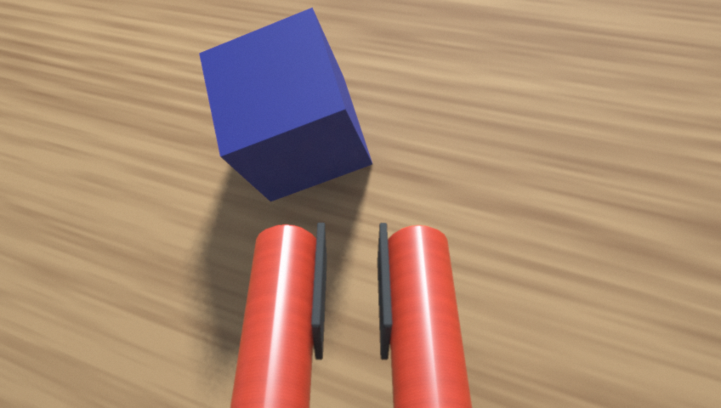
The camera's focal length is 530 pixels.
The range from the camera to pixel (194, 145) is 0.193 meters.
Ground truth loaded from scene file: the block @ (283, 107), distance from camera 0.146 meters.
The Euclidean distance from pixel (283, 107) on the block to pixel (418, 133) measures 0.05 meters.
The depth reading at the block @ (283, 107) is 0.146 meters.
